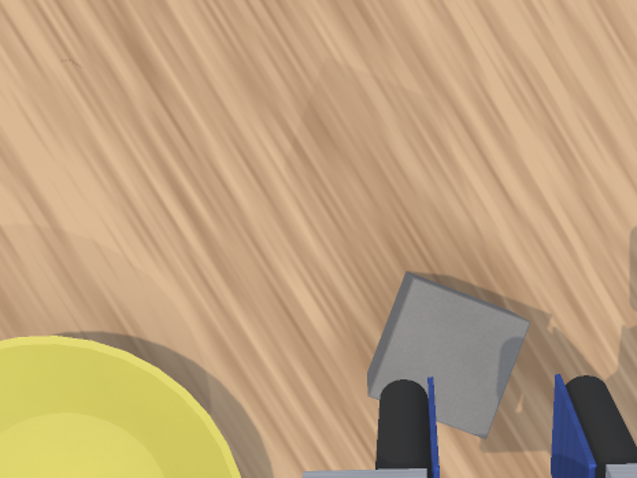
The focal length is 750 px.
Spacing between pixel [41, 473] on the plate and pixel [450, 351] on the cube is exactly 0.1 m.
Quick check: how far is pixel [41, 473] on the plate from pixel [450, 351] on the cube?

It comes to 0.1 m.

